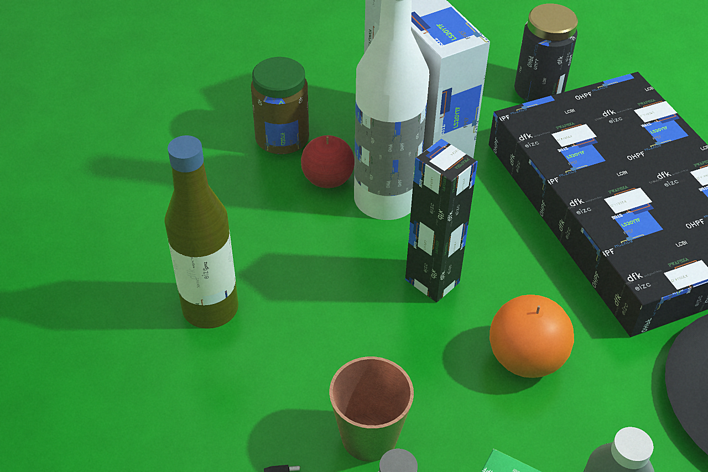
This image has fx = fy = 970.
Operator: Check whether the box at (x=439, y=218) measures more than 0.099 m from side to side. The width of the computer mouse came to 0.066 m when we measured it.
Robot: No.
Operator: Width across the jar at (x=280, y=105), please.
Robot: 0.064 m.
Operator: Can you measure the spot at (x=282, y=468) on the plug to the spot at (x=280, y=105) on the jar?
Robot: 0.431 m.
